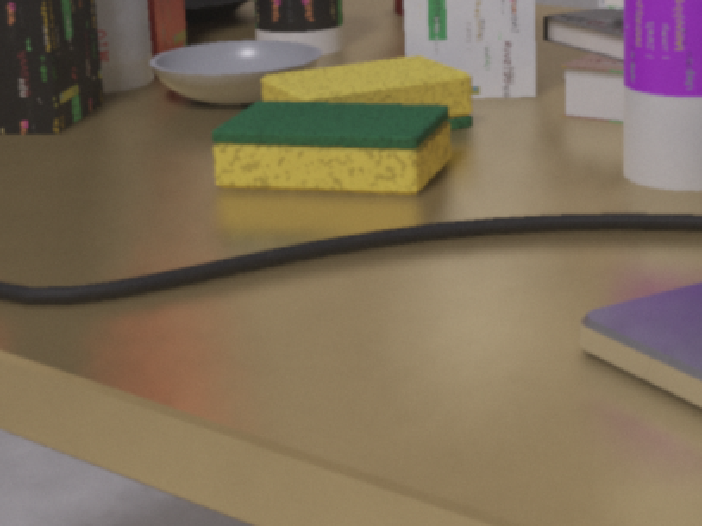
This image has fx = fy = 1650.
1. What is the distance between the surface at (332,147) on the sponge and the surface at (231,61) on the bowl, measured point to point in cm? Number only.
25
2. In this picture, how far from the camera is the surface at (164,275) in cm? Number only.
59.8
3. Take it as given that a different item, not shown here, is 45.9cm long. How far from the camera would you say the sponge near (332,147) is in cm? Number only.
70.8
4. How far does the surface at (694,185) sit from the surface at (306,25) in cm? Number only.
37.2
